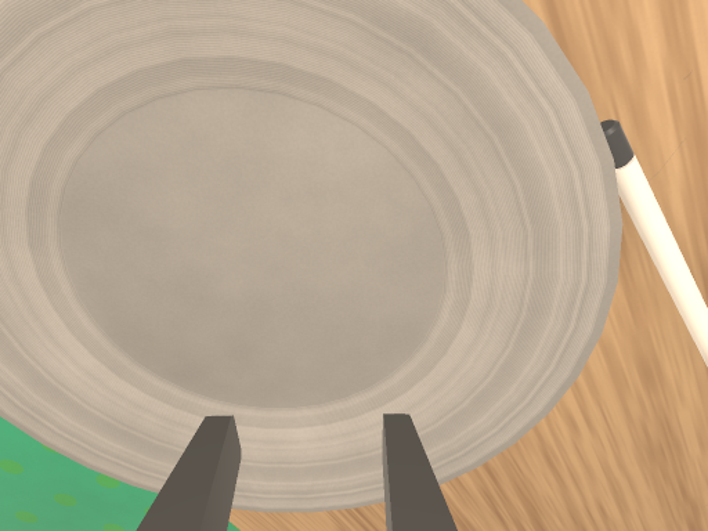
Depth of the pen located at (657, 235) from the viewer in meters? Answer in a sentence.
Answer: The pen located at (657, 235) sits 0.149 m from the camera.
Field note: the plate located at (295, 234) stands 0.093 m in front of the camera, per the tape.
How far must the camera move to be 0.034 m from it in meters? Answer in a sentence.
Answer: That comes to 0.059 m.
